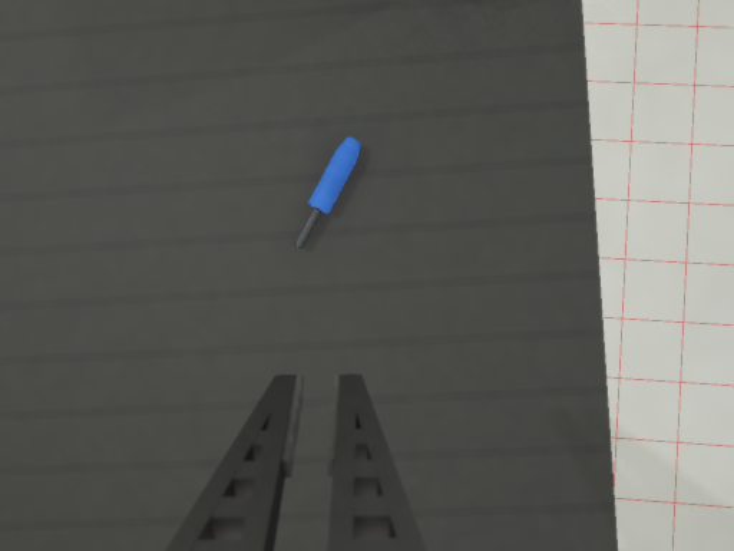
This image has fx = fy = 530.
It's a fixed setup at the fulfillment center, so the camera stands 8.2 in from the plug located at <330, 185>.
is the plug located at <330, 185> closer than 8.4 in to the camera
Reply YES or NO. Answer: YES.
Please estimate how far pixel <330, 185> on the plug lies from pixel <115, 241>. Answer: 3.7 in.
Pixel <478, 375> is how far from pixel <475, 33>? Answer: 5.5 in.
